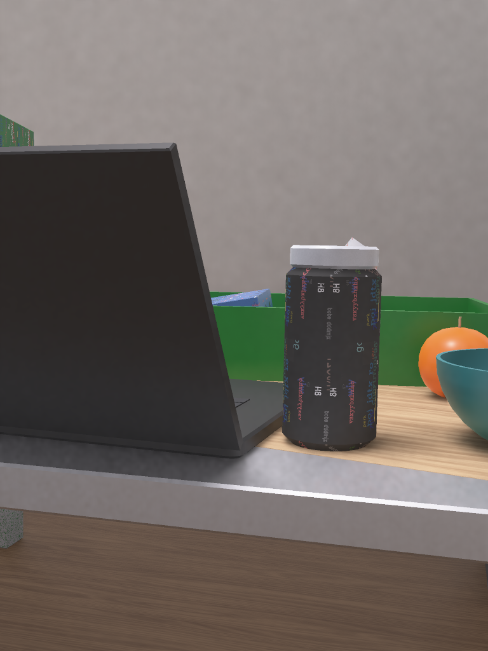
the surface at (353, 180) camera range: 400.3 cm
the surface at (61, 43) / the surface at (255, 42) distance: 90.1 cm
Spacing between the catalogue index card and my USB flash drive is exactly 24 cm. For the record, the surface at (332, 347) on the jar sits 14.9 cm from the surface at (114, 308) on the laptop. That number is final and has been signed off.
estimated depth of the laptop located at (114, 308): 45.9 cm
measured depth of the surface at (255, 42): 375.5 cm
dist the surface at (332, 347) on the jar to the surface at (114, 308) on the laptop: 14.9 cm
